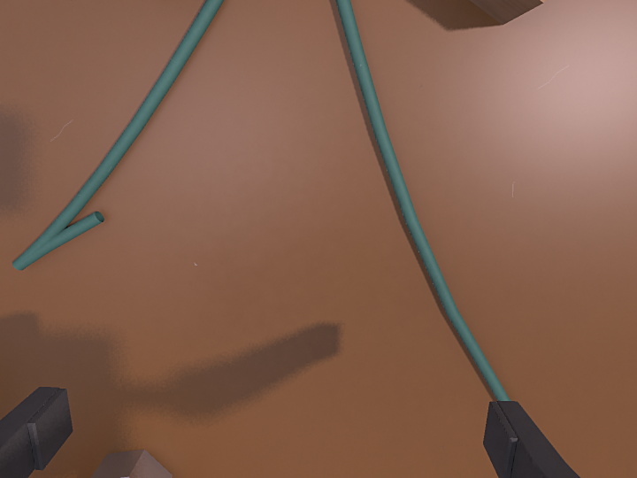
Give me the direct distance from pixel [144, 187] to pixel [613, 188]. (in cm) 18 centimetres.
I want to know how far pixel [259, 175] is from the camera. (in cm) 17.6 centimetres.
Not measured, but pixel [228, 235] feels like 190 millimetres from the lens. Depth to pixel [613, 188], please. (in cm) 17.2 centimetres.
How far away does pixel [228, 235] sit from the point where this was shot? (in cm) 18.3 centimetres.
